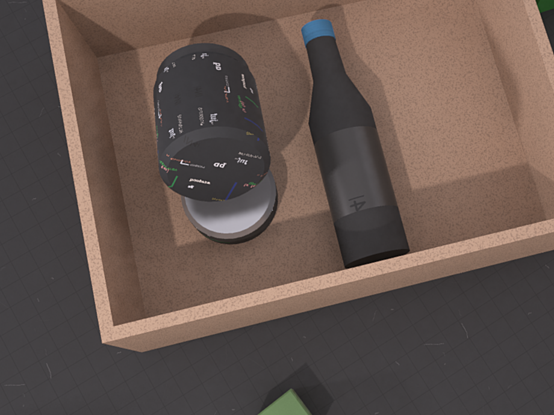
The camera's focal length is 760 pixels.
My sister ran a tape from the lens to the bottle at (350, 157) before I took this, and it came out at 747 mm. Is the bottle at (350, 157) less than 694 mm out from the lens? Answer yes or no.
no
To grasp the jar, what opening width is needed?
97 mm wide.
